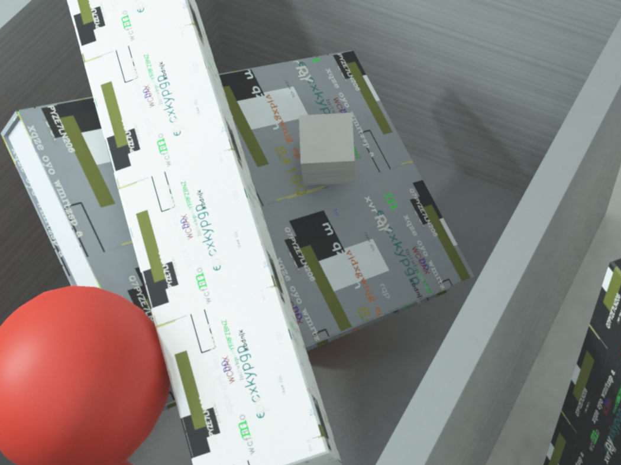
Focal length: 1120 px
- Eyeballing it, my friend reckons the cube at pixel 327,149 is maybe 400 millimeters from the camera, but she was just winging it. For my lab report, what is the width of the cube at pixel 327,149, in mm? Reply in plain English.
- The width across the cube at pixel 327,149 works out to 23 millimeters.
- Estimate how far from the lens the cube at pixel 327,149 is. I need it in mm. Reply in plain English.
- The camera depth at the cube at pixel 327,149 is 486 millimeters.
